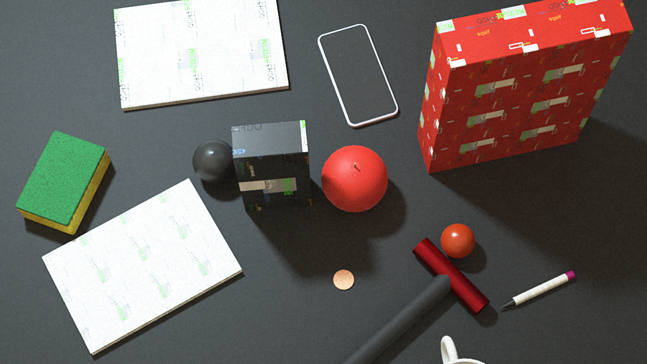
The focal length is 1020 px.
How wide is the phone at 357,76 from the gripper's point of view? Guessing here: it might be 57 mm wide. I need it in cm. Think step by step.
Distance from the camera ≈ 137.5 cm
Edge pixels: (333, 84), (382, 66)
Span in the image = √((382 - 333)² + (84 - 66)²) = 52 px
True span = distance from the camera × span in the image / focal length = 137.5 × 52 / 1020 = 7.0 cm
